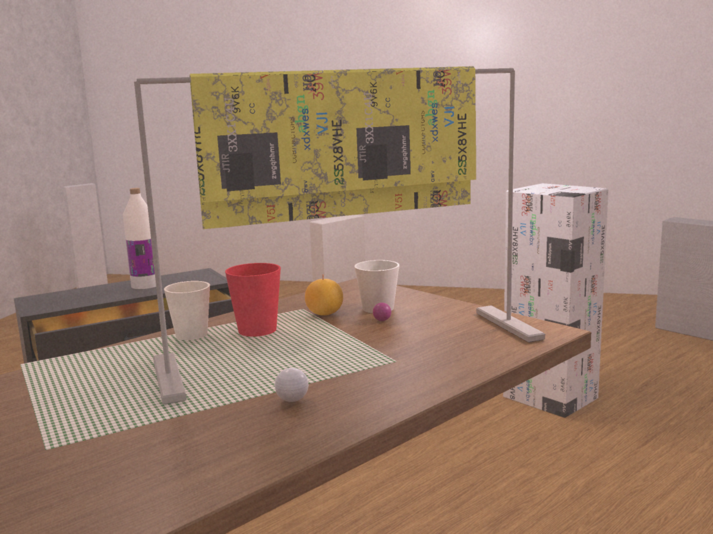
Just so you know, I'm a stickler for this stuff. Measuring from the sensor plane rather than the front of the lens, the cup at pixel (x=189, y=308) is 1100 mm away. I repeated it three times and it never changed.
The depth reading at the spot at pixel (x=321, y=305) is 1188 mm.
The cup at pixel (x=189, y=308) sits 1100 mm from the camera.
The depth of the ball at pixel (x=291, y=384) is 859 mm.
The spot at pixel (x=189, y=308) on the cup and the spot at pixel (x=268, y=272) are 143 mm apart.
